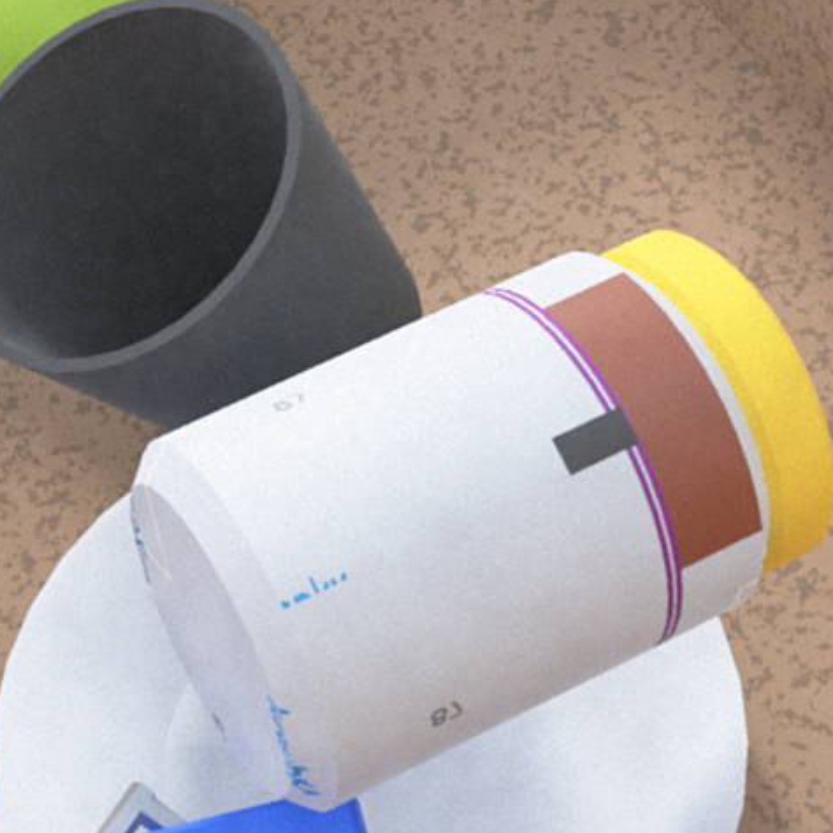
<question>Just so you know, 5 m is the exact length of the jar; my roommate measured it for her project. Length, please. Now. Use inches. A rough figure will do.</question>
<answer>About 5 inches, going by the photo. Is 5 m a typo?</answer>
